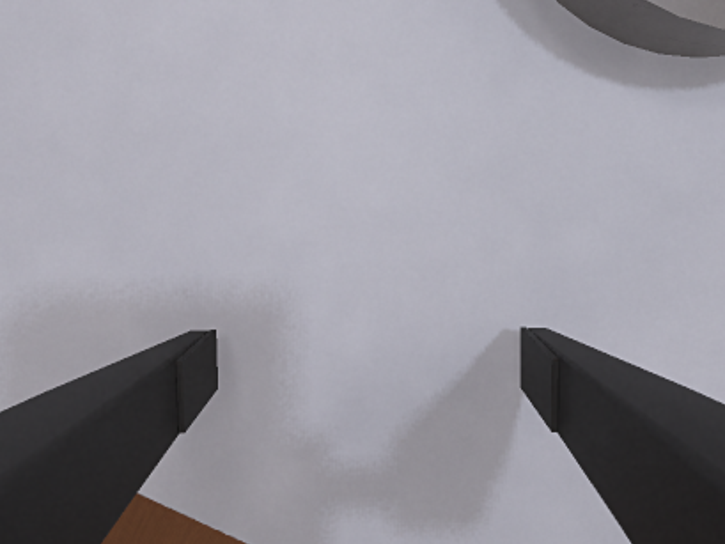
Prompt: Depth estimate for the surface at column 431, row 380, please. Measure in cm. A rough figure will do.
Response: 14 cm

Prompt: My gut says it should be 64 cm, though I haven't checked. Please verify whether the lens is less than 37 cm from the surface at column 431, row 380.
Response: Yes

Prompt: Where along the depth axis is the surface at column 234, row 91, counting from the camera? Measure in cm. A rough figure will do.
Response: 13 cm

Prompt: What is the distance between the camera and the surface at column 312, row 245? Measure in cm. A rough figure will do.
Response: 14 cm

